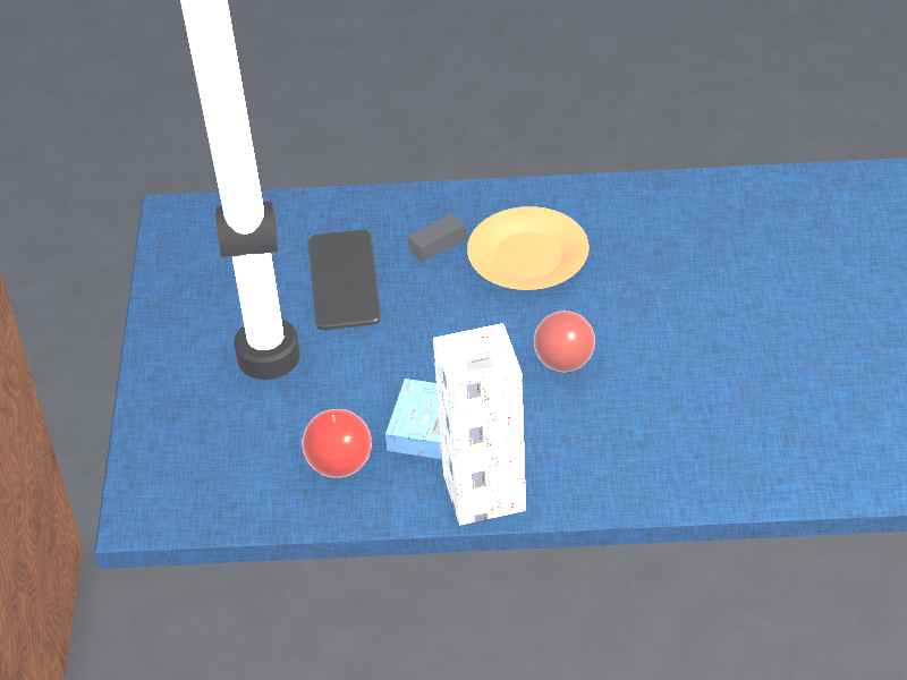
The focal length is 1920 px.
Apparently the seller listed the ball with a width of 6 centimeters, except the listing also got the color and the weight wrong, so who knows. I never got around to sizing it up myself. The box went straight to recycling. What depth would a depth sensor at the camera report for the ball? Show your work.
Actual span ≈ 6.5 cm
Edge pixels: (534, 341), (594, 341)
Span in pixels = 594 - 534 = 60 px
Distance = focal length * actual span / span in pixels = 1920 * 6.5 / 60 = 208.0 cm
